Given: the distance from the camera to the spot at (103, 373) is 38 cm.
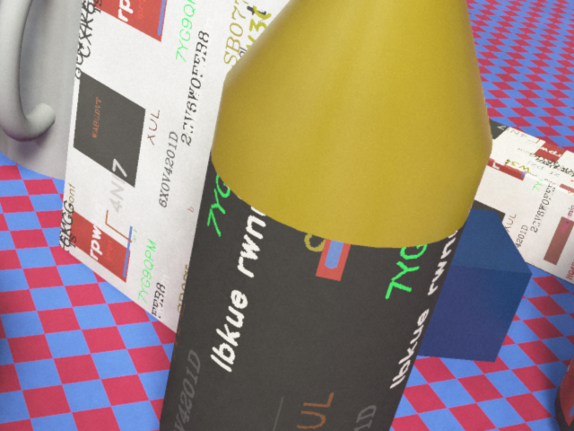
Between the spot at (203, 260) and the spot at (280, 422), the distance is 5.6 cm.
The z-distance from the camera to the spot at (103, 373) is 38 cm.
